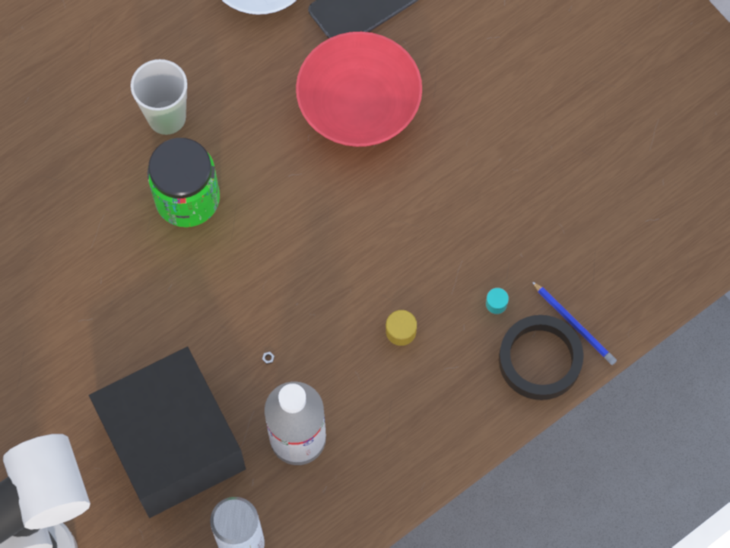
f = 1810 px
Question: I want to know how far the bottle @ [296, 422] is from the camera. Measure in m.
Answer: 2.02 meters.

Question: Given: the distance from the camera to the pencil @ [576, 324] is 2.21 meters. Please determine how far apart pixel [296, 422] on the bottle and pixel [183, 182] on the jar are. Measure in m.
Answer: 0.34 meters.

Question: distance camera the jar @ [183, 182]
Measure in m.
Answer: 2.17 meters.

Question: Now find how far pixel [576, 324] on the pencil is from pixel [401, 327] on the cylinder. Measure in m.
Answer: 0.21 meters.

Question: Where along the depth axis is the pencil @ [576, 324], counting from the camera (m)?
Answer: 2.21 meters.

